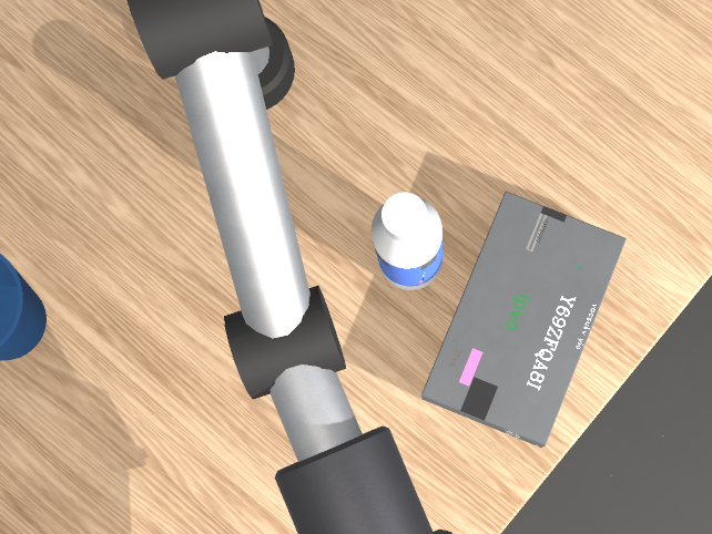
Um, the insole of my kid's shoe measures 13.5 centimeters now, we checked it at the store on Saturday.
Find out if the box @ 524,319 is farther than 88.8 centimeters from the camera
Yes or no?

no

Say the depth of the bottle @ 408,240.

69.7 centimeters

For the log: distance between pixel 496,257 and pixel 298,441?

22.9 centimeters

